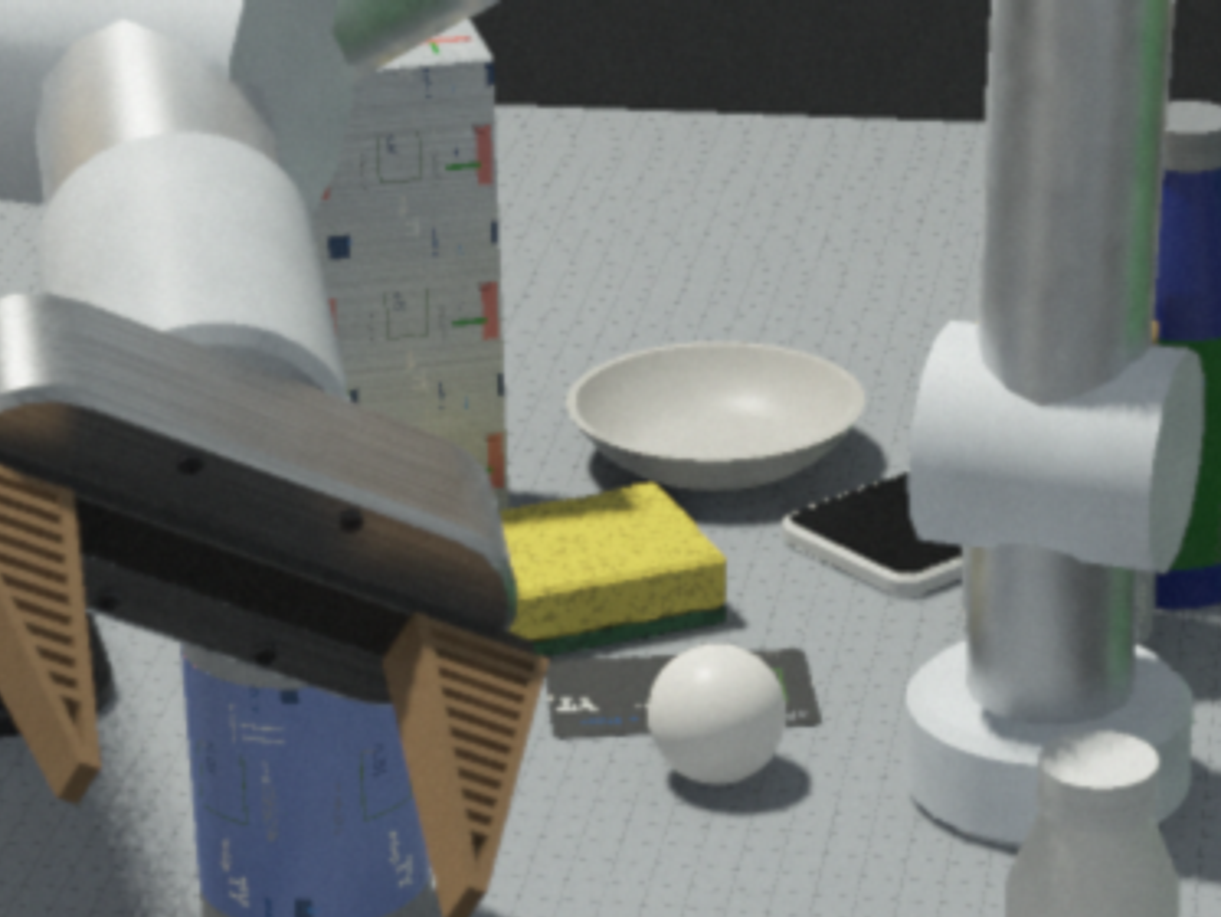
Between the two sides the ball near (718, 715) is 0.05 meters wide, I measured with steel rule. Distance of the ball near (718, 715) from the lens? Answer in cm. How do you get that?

True span ≈ 5.0 cm (as stated)
Endpoints: (649, 713), (783, 713)
Apparent span = 783 − 649 = 134 px
Focal length ≈ 4140 px
Distance = focal length × true span ÷ apparent span = 4140 × 5.0 ÷ 134 = 154.5 cm
